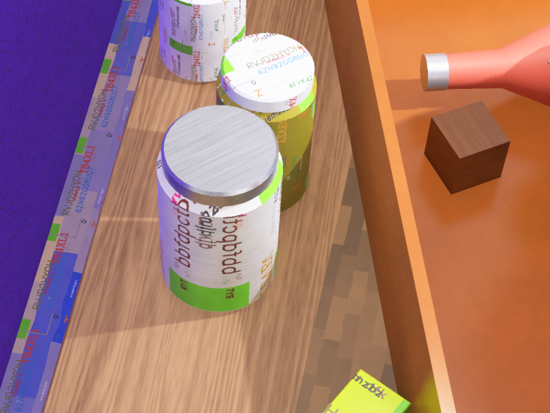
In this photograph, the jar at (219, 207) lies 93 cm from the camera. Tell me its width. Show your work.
Distance: about 93.0 cm (as stated)
Edge pixels: (158, 208), (279, 208)
Apparent size = 279 - 158 = 121 px
Focal length: about 1350 px
Real size = distance * apparent size / focal length = 93.0 * 121 / 1350 = 8.3 cm
